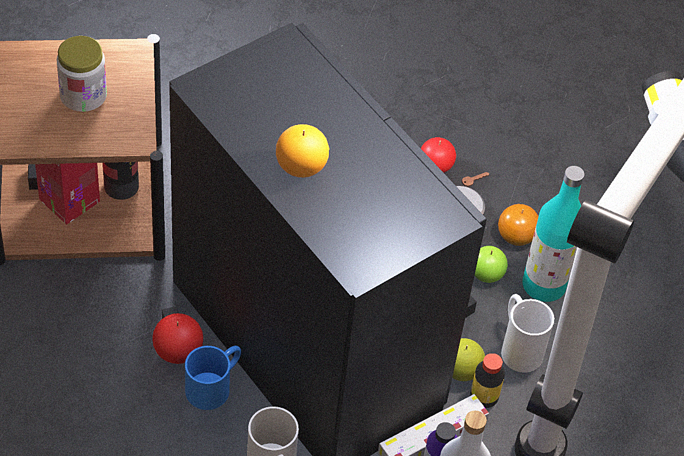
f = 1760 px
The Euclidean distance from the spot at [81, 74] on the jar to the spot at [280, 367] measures 0.55 m.
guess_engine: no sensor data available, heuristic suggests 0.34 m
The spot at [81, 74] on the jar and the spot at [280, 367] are 0.55 m apart.
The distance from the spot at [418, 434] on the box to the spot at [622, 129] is 0.79 m.
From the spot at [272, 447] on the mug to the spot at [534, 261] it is 0.54 m.
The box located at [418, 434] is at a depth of 2.77 m.
